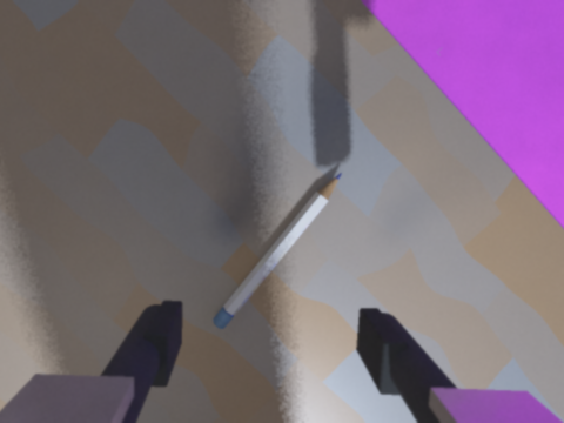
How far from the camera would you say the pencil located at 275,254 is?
approximately 0.201 m
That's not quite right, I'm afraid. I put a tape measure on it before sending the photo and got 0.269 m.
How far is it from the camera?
0.269 m
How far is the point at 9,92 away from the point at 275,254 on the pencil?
approximately 0.19 m
